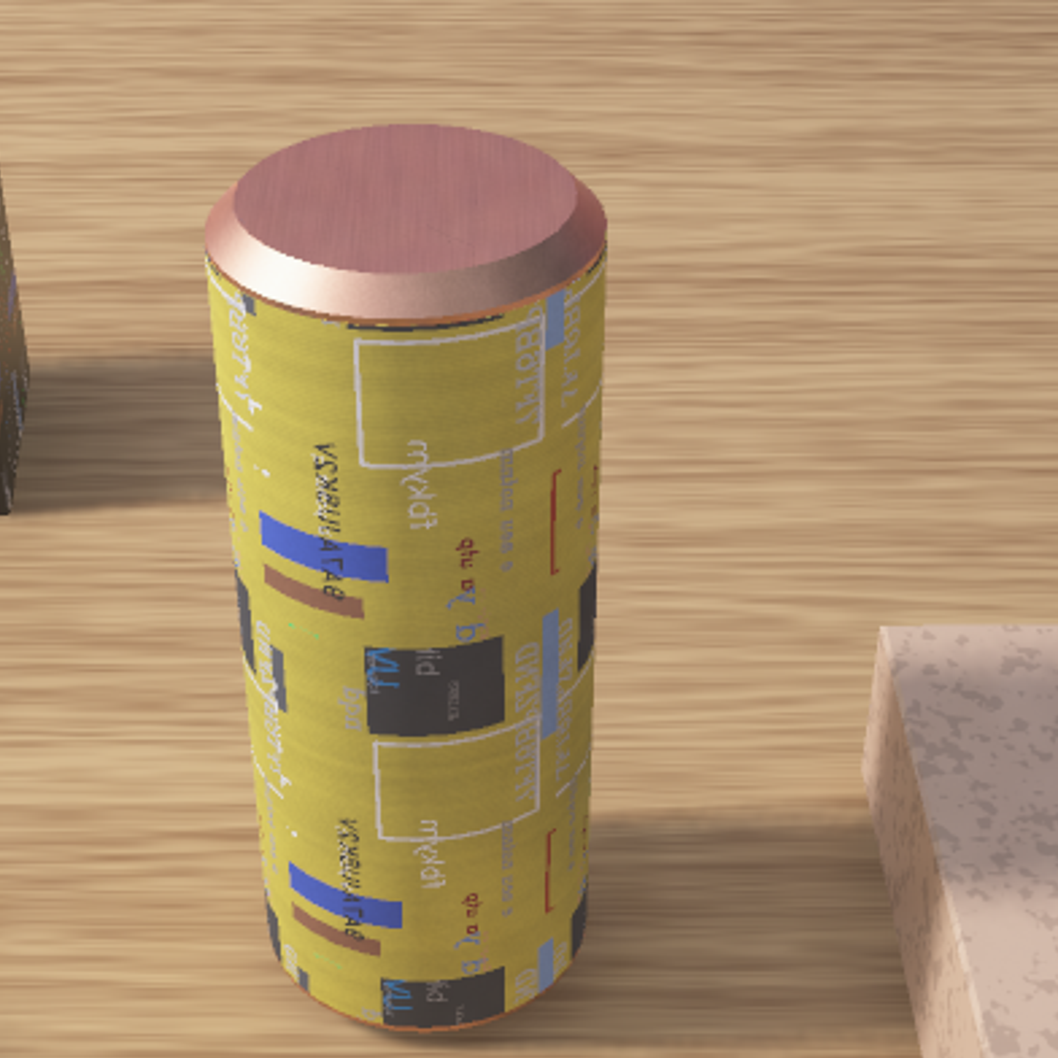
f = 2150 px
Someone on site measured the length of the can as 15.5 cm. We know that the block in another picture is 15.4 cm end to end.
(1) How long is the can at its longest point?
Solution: According to the information above, 15.5 cm.
